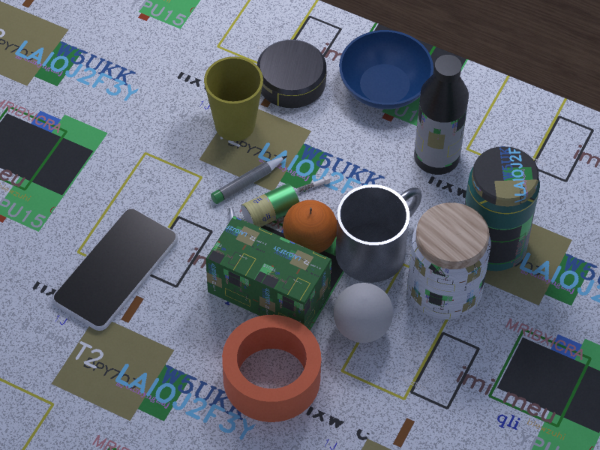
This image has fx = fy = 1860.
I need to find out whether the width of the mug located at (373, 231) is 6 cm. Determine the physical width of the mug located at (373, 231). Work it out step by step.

Distance from the camera ≈ 208.0 cm
Endpoints: (337, 231), (406, 236)
Size in pixels = sqrt((406 - 337)^2 + (236 - 231)^2) = 69 px
Actual size = distance from the camera * size in pixels / focal length = 208.0 * 69 / 1860 = 7.7 cm
